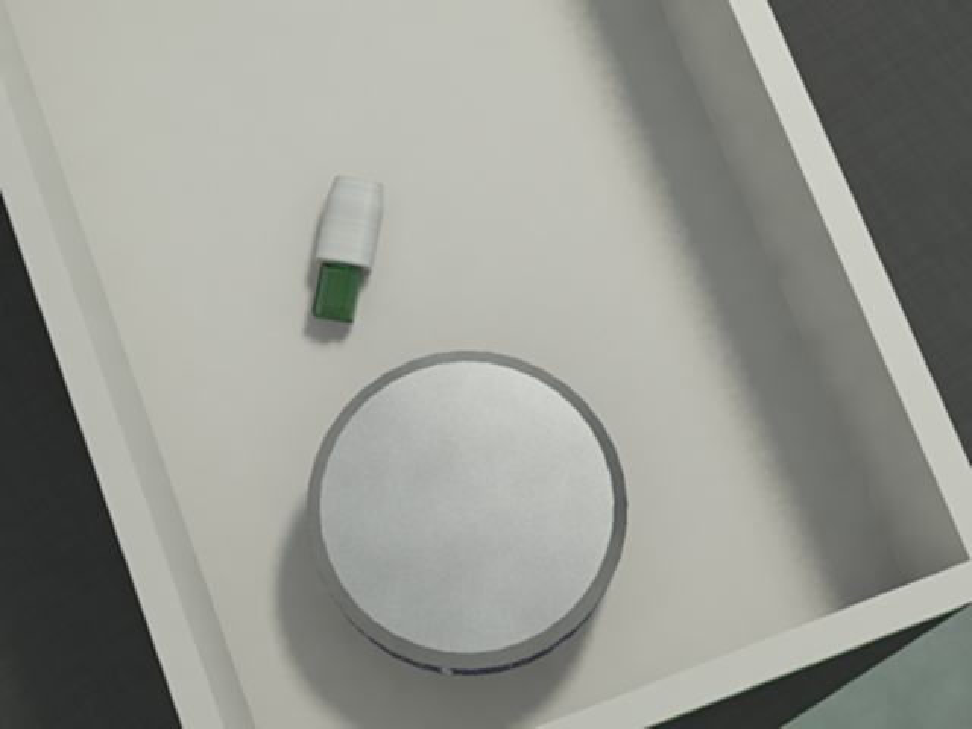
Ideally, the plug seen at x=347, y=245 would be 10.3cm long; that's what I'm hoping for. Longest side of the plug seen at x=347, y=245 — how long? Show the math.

Depth ~ 55.3 cm
Edges: (332, 319), (360, 178)
Span in the image = sqrt((360 - 332)**2 + (319 - 178)**2) = 144 px
Focal length ~ 1960 px
Real span = depth * span in the image / focal length = 55.3 * 144 / 1960 = 4.1 cm
